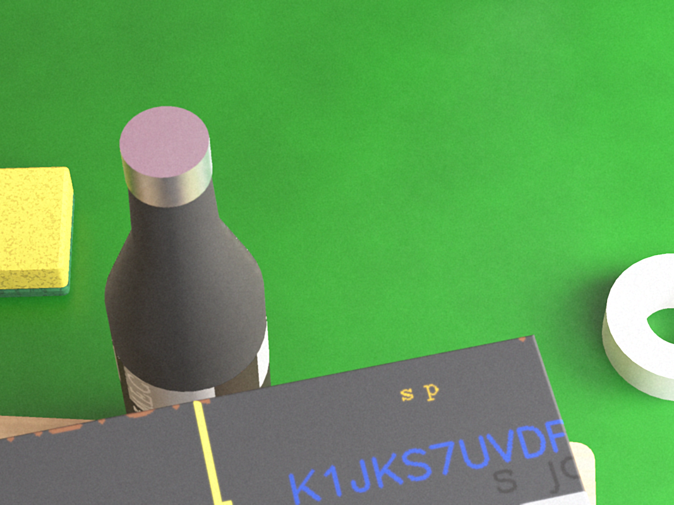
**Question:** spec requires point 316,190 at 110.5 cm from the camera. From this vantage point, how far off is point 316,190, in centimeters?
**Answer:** About 90.6 cm

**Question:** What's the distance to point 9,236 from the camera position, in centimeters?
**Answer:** About 86.1 cm

